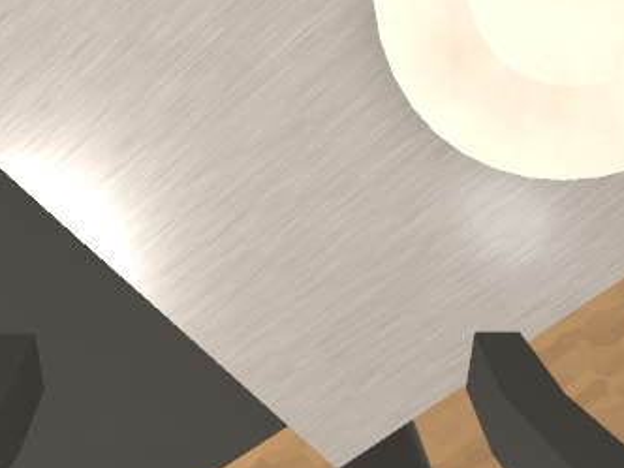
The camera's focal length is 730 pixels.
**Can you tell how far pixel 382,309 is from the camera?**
Approximately 53.1 centimeters.

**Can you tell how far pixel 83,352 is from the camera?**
I'd say 51.8 centimeters.

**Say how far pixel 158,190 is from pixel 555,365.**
My estimate is 118.7 centimeters.

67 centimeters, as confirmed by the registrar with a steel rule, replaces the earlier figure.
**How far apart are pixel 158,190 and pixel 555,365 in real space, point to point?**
That's given as 67 centimeters.

